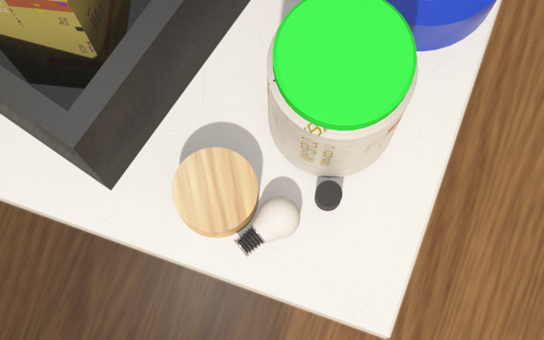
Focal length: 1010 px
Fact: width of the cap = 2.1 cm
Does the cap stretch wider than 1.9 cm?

Yes.

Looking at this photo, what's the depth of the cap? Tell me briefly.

The distance between the lens and the cap is 79.1 cm.

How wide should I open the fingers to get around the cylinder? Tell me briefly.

Measured across, the cylinder comes to 6.7 cm.

